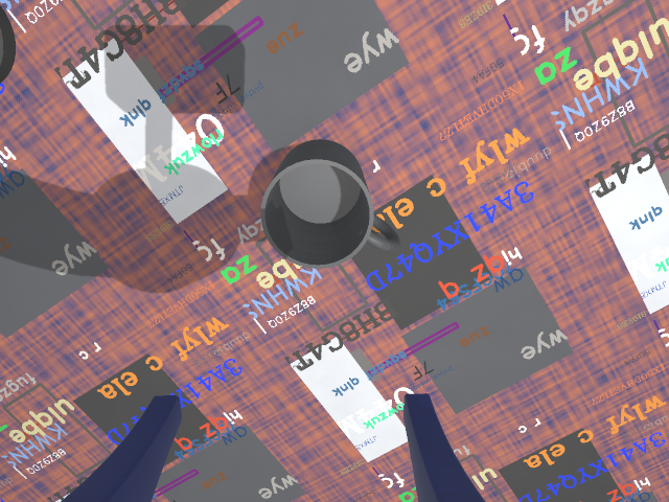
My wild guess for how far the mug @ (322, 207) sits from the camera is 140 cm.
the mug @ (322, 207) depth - 46.4 cm
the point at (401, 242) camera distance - 48 cm
